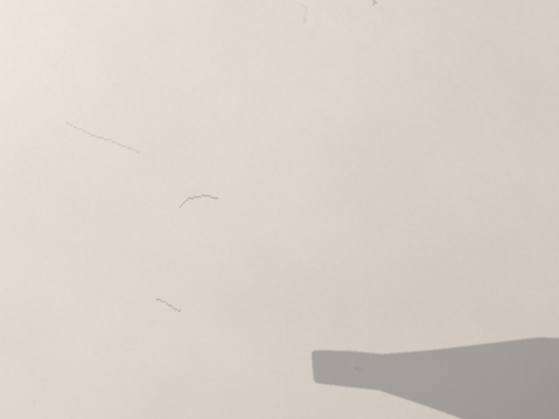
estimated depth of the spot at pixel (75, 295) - 18.1 centimetres.
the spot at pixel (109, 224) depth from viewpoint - 17.4 centimetres.
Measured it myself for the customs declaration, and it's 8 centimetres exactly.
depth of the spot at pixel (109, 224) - 8 centimetres.
